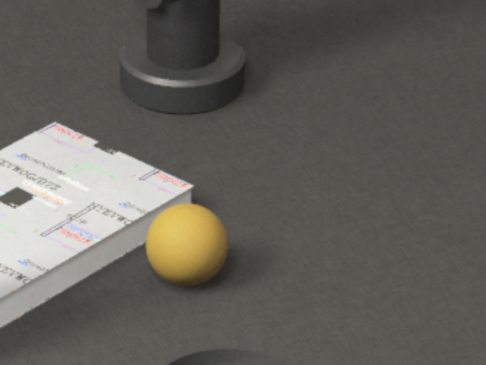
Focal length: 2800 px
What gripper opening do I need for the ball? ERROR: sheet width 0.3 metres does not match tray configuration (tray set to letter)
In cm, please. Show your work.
Depth ≈ 225.4 cm
Edge pixels: (147, 244), (227, 244)
Span in pixels = 227 − 147 = 80 px
Real span = depth × span in pixels / focal length = 225.4 × 80 / 2800 = 6.4 cm
